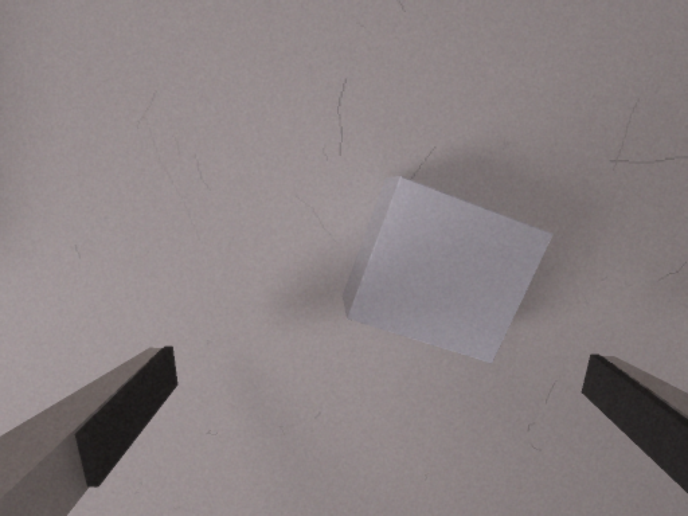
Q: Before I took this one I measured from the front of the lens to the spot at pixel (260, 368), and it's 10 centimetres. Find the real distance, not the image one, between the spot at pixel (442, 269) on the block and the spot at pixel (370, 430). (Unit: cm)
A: It comes to 6.3 centimetres.
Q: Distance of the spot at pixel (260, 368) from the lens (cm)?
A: The depth is 10 centimetres.
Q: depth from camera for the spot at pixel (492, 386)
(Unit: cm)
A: 10.7 centimetres from the camera.
